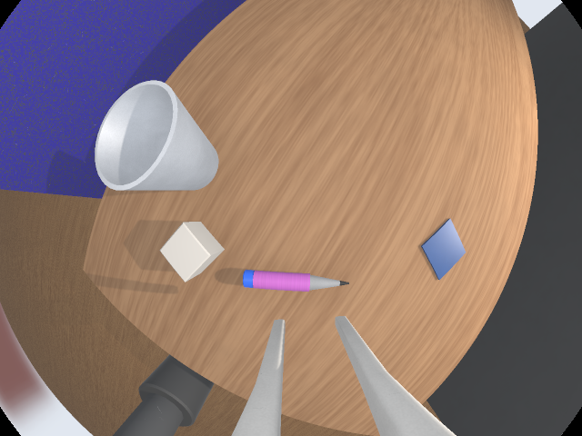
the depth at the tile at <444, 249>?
about 0.182 metres

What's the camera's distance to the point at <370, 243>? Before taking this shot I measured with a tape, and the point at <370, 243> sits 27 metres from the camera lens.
27 metres can't be right. It looks like about 0.187 metres.

